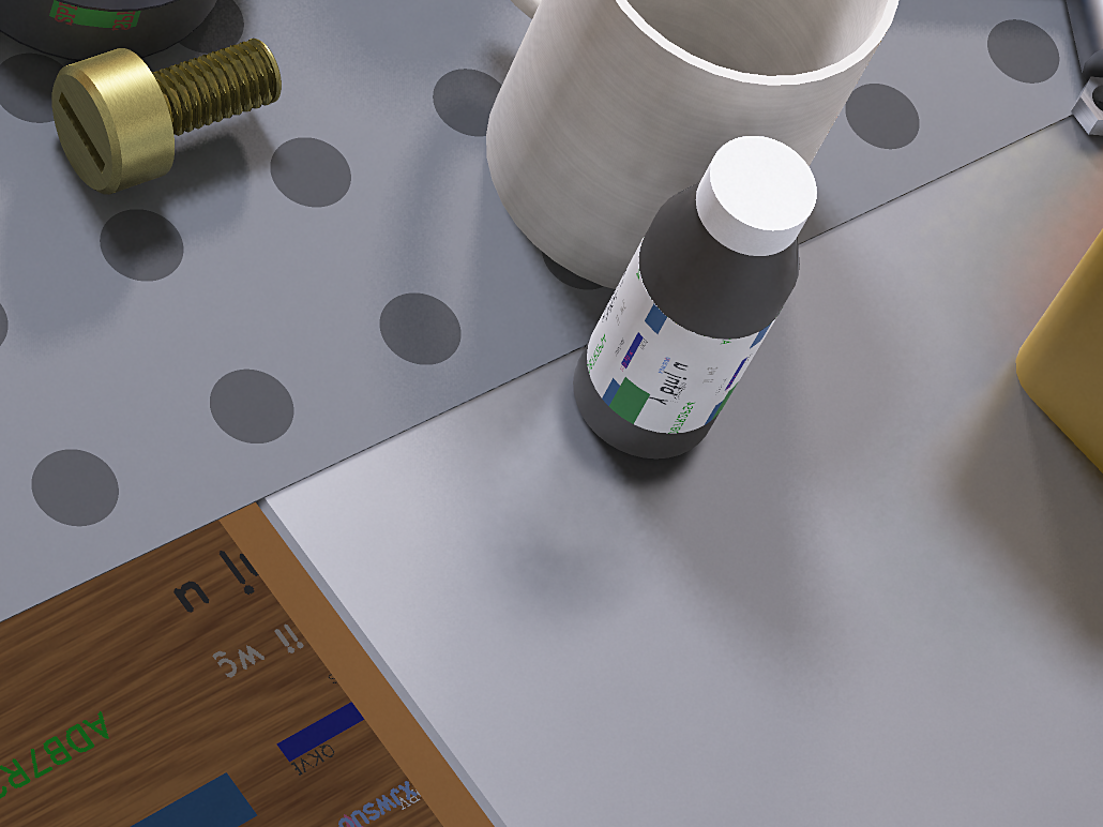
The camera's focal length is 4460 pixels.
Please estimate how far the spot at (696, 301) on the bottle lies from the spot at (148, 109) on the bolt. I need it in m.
Looks like 0.17 meters.
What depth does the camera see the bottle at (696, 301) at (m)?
Roughly 1.21 meters from the viewpoint.
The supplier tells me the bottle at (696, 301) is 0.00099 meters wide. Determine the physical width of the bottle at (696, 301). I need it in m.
I think there's been a mix-up: it looks like 0.04 meters, not 0.00099 meters.
